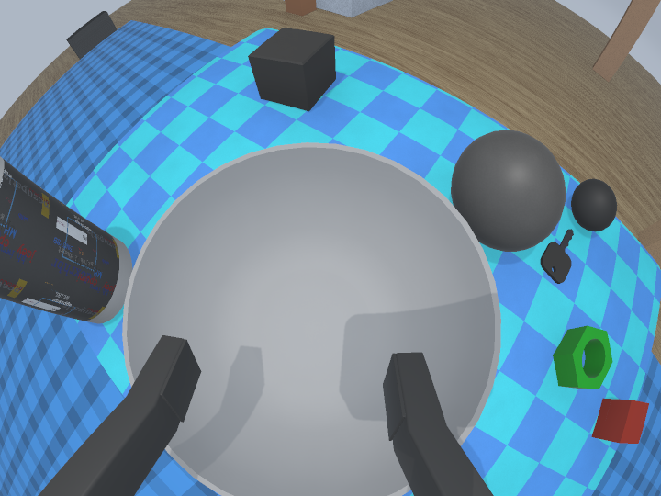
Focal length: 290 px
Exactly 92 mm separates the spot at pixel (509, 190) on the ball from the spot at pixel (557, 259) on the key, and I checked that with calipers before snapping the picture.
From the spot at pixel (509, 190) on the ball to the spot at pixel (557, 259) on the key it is 92 mm.
